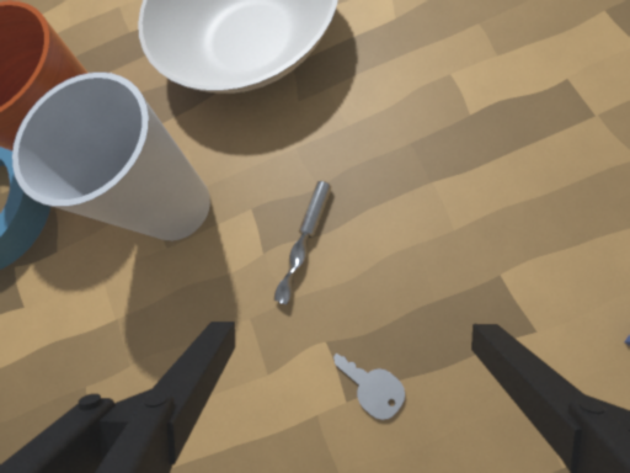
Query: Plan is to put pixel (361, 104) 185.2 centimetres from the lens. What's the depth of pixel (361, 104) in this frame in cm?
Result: about 27.5 centimetres
